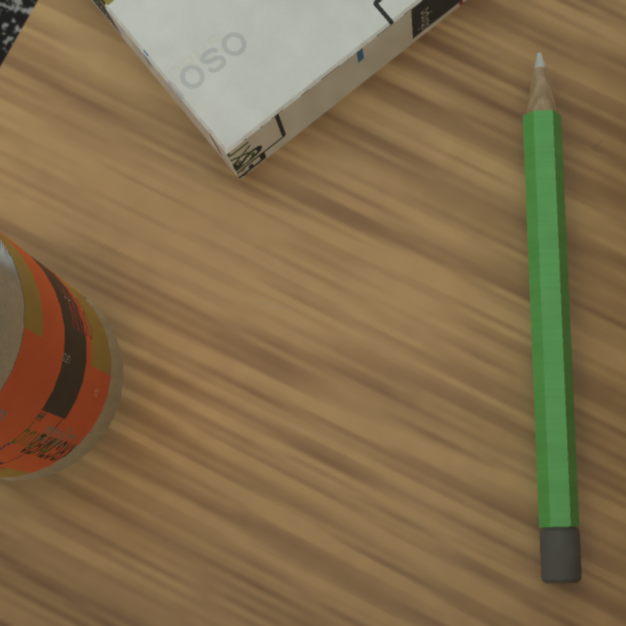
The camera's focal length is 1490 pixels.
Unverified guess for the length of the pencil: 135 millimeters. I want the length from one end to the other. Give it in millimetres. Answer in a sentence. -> The span of the pencil along its longest direction is 143 millimeters.
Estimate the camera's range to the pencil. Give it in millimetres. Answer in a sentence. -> The depth at the pencil is 390 millimeters.
